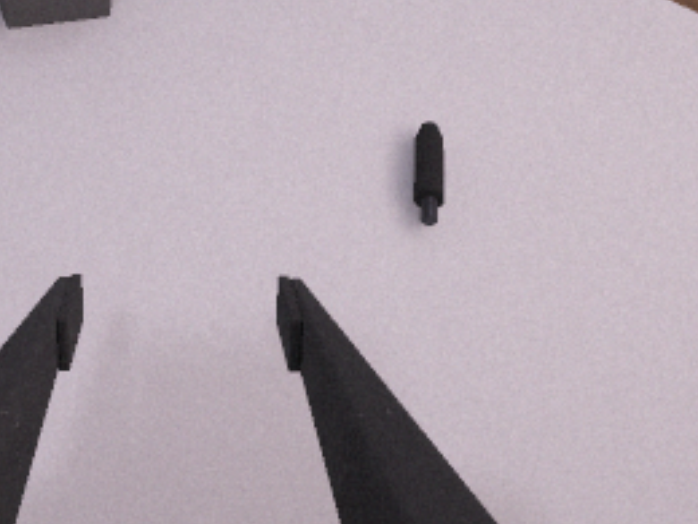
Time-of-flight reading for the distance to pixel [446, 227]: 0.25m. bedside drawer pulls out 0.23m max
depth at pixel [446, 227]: 0.25m.
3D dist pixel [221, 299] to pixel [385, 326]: 0.05m.
